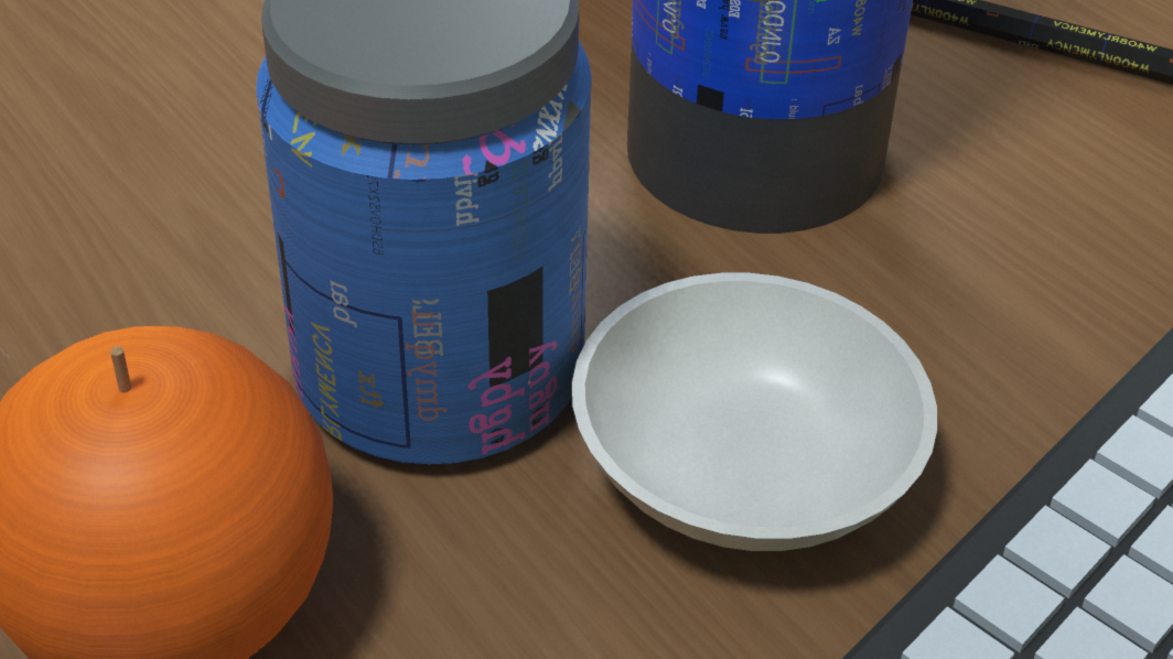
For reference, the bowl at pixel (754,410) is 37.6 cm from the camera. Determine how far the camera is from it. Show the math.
Depth ≈ 37.6 cm (given)
There's nothing to calculate: the depth is 37.6 cm.
